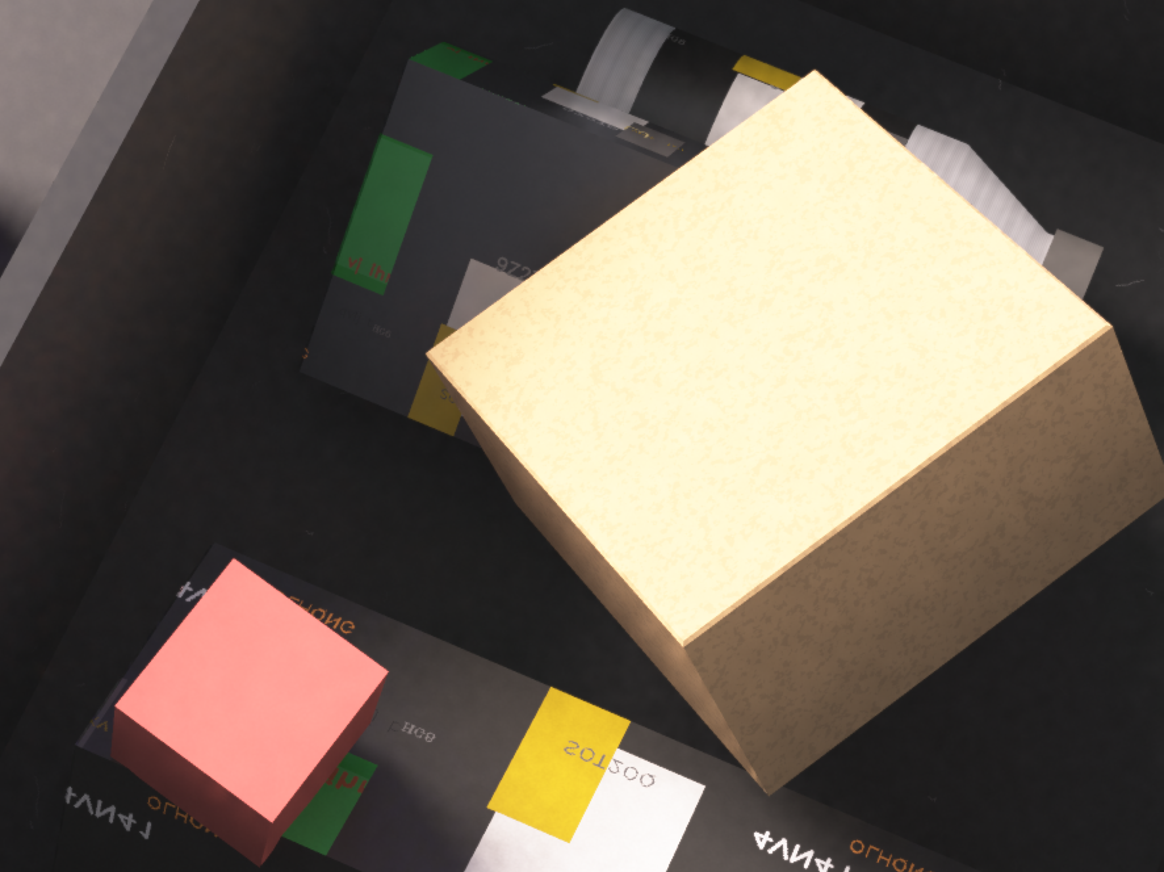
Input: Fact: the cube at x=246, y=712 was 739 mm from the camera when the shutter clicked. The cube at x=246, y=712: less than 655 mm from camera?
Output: No.
